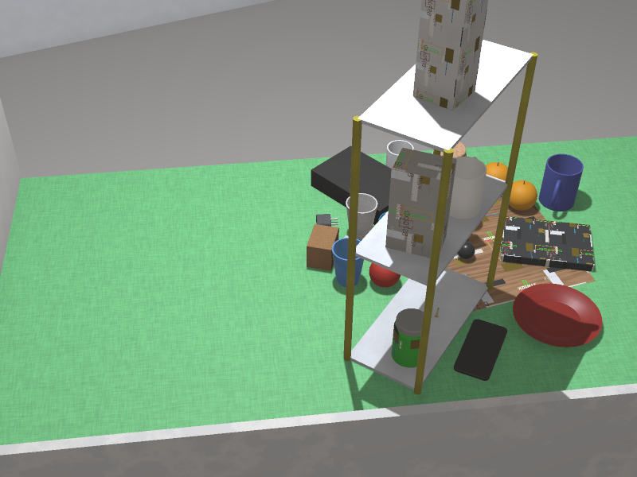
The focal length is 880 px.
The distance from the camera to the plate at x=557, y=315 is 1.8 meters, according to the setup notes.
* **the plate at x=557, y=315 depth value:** 1.8 meters
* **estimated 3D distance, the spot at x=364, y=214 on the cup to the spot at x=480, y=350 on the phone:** 0.4 meters
